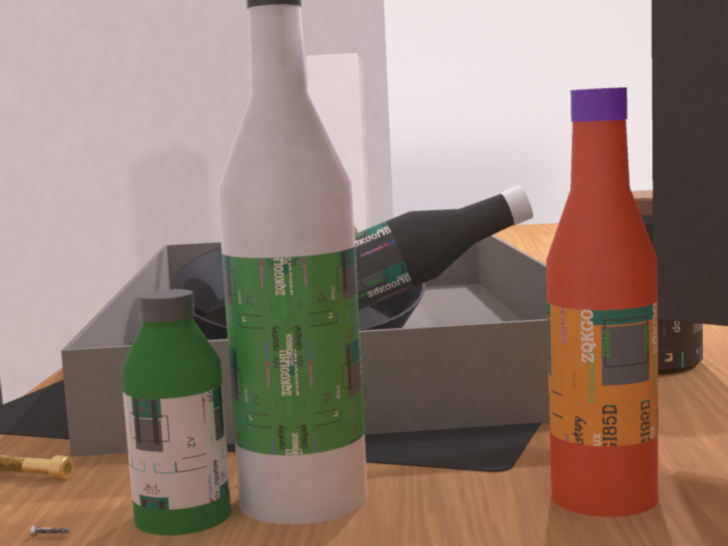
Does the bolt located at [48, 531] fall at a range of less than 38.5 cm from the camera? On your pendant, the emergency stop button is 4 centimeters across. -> no
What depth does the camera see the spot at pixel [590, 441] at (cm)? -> 56
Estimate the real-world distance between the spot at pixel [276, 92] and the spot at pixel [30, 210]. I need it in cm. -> 325.3
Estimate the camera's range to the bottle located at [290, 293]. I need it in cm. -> 55.5
